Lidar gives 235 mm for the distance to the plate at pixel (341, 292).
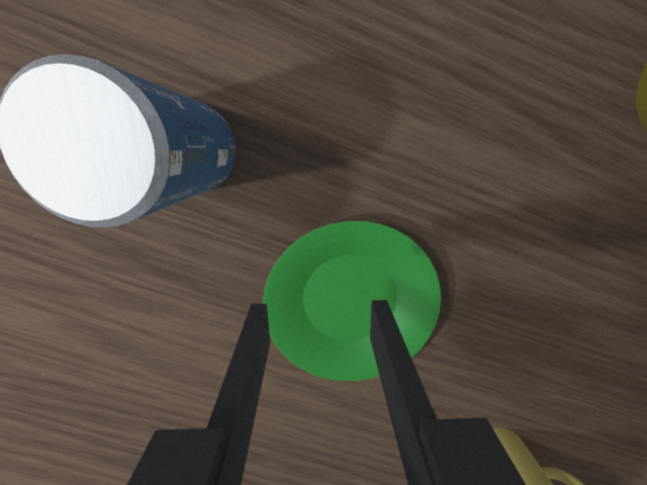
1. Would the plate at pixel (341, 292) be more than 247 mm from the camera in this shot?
No.
